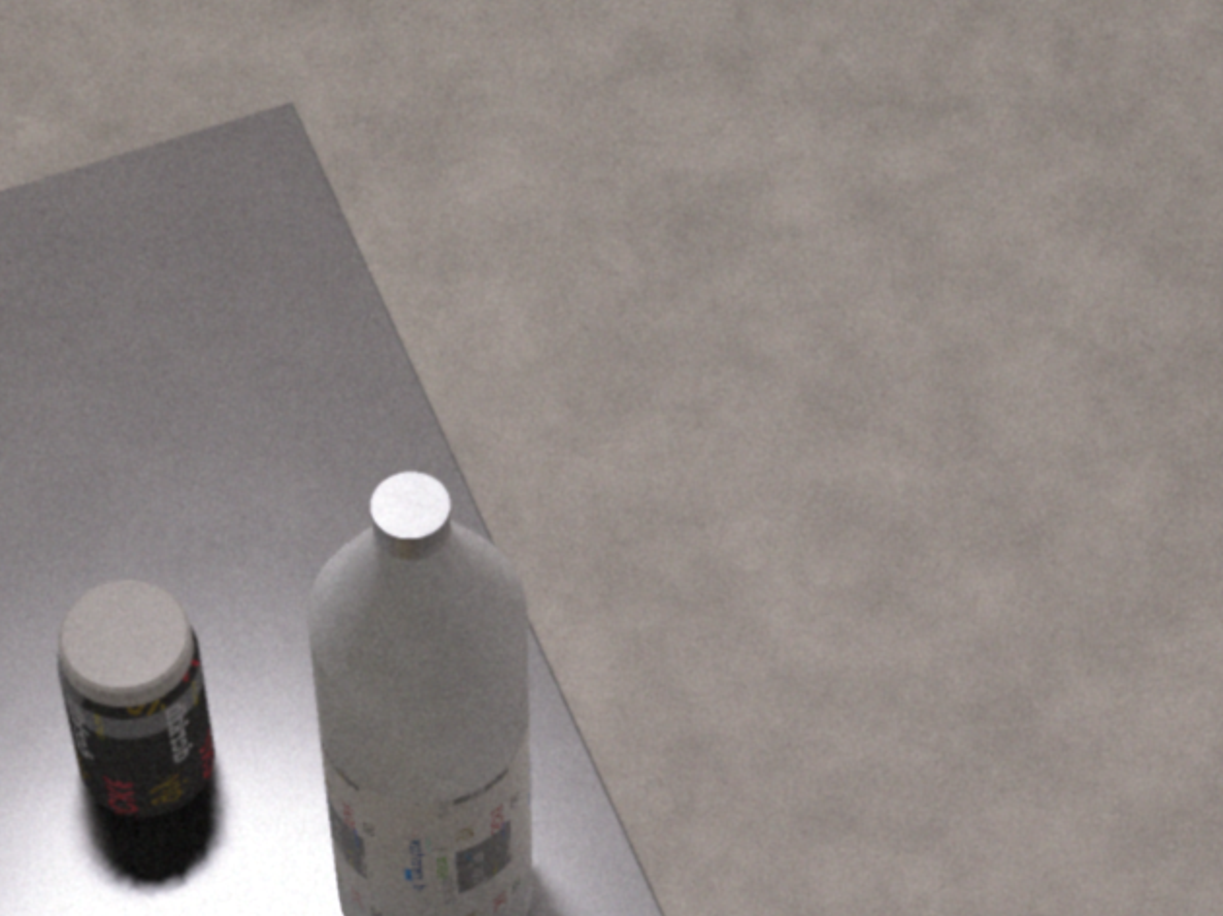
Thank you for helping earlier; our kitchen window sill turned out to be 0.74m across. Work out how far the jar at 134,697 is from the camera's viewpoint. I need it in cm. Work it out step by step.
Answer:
Real span ≈ 6.0 cm
Endpoints: (66, 710), (204, 687)
Span in the image = √((204 - 66)² + (710 - 687)²) = 140 px
Focal length ≈ 3910 px
Depth = focal length × real span / span in the image = 3910 × 6.0 / 140 = 167.6 cm
